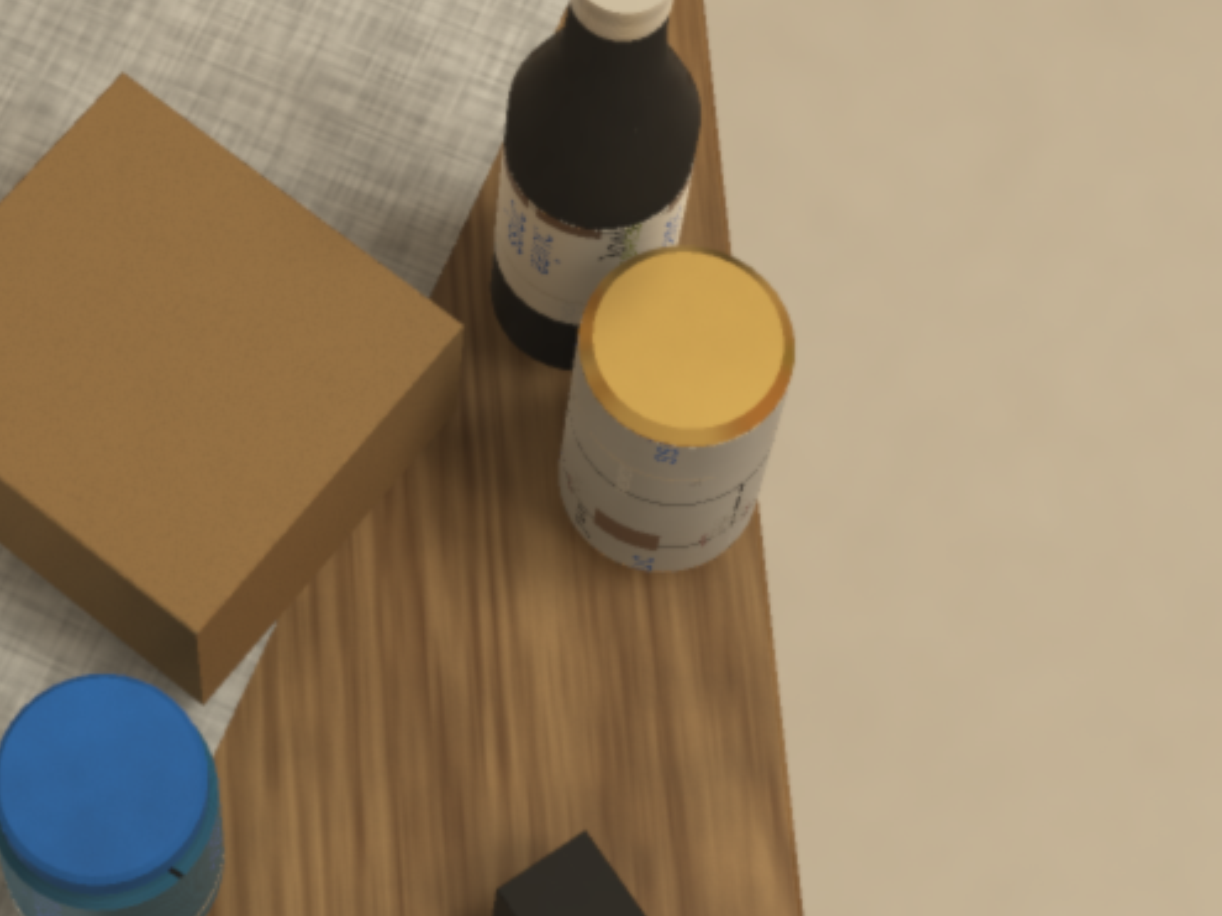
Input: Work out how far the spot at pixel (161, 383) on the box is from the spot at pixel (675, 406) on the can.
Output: 16.6 centimeters
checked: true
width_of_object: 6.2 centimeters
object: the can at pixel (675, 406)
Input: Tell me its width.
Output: 6.2 centimeters
